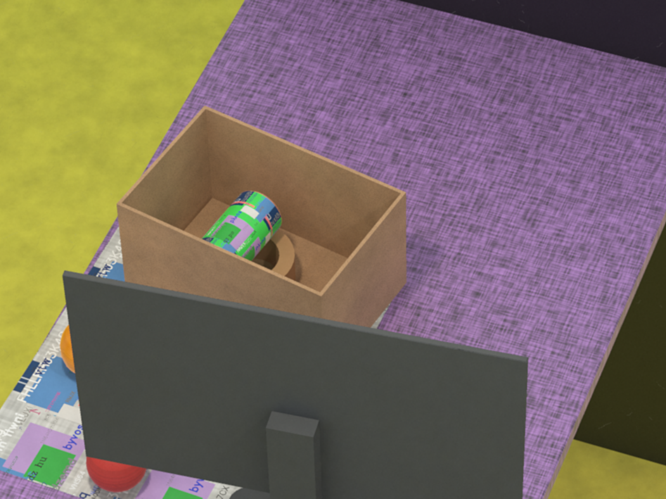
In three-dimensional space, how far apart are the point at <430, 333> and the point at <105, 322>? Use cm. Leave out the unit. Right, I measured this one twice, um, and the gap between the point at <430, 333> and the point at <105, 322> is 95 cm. 95
